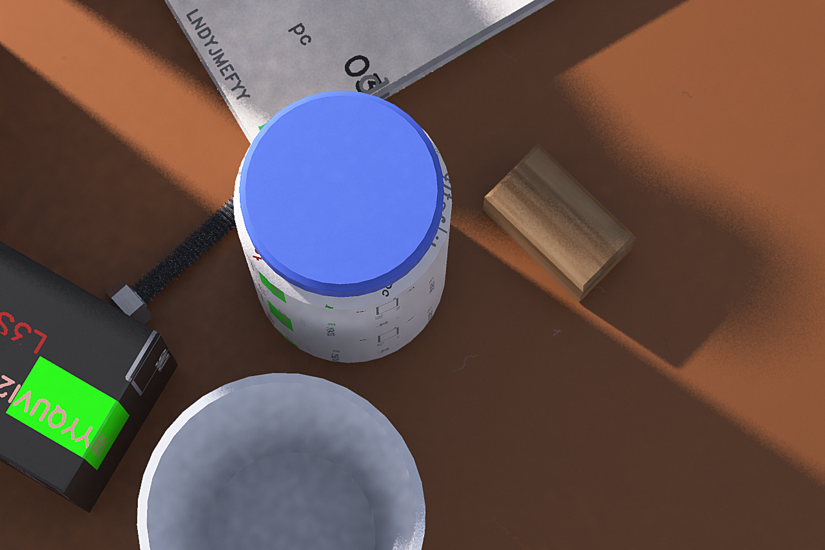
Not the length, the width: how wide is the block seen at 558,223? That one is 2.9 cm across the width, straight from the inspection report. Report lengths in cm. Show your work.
Physical size = 2.9 cm (from the question)
There's nothing to calculate: the width is 2.9 cm.
